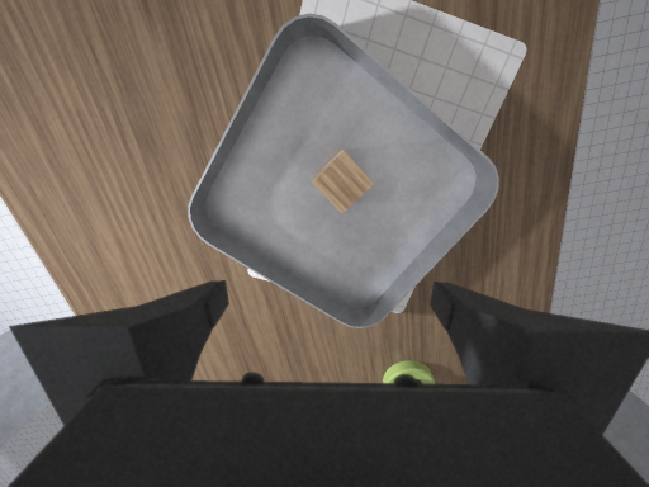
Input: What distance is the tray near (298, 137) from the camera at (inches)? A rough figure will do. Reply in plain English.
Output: Roughly 13 in from the viewpoint.
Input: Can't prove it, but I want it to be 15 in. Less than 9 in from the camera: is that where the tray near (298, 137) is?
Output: No
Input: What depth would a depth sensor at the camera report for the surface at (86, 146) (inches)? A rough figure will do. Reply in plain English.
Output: It's 13 in away.
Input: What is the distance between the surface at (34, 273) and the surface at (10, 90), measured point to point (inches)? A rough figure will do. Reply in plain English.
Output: Roughly 54 in in a straight line.
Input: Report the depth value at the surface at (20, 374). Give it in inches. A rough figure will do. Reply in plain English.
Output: I'd estimate 50 in.
